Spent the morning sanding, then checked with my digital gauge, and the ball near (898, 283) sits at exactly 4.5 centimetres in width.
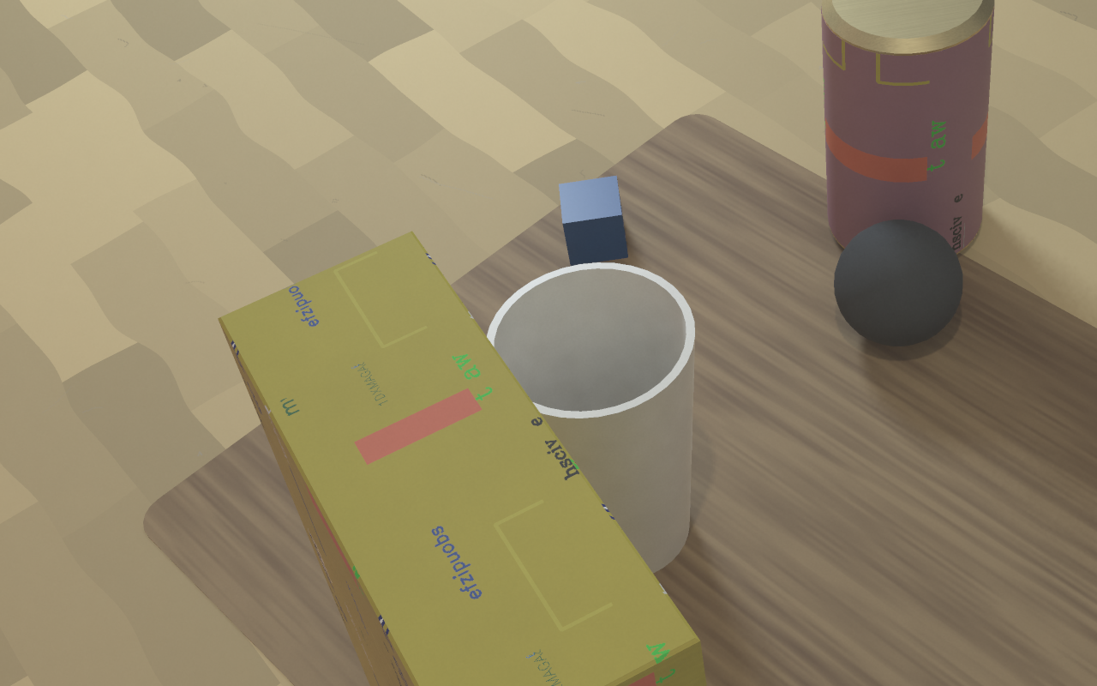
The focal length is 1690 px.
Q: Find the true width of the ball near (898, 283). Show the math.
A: True size ≈ 4.5 cm (your figure)
Answer: 4.5 cm
